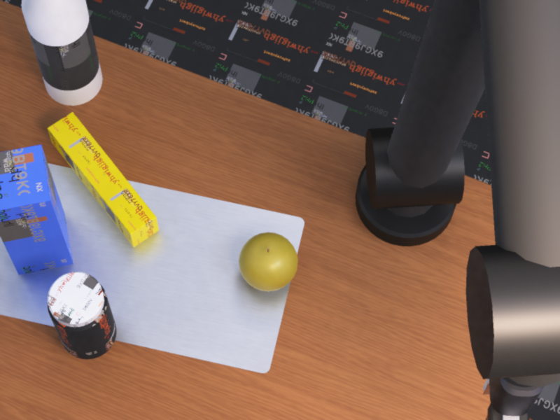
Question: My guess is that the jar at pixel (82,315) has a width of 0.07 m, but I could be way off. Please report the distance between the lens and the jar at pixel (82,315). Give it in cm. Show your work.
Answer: Real size: about 6.5 cm
Edges: (54, 324), (109, 306)
Apparent size = sqrt((109 - 54)^2 + (324 - 306)^2) = 58 px
Focal length: about 1290 px
Distance = focal length * real size / apparent size = 1290 * 6.5 / 58 = 144.6 cm
